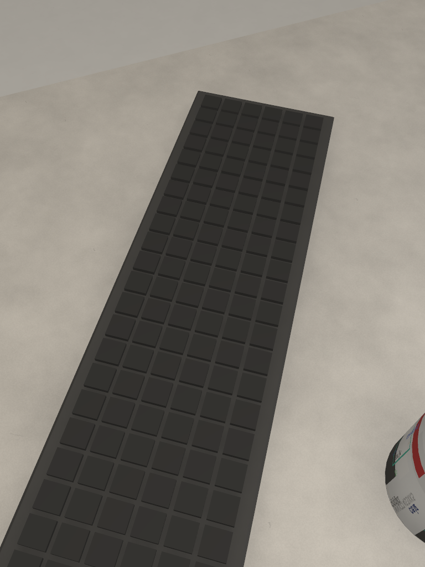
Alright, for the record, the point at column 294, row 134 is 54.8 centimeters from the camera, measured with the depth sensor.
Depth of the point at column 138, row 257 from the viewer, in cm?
45.7 centimeters
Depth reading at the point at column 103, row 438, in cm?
37.1 centimeters
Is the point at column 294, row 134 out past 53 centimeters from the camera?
yes
